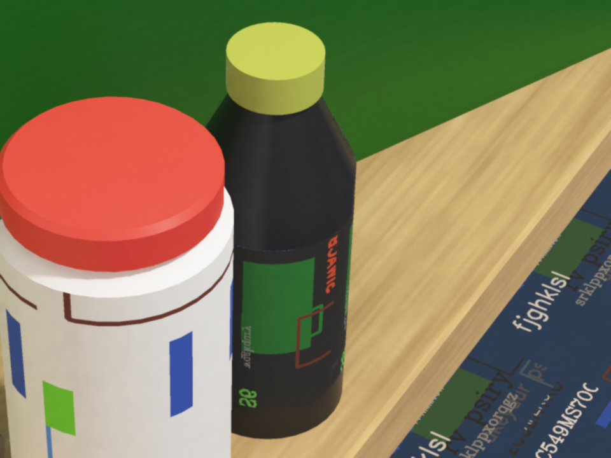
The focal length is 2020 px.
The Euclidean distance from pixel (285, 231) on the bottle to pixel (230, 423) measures 0.062 meters.
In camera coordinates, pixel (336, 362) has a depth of 0.677 meters.
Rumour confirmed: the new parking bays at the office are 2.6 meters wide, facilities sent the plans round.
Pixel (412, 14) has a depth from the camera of 0.769 meters.
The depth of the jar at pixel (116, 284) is 0.551 meters.
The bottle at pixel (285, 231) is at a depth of 0.622 meters.
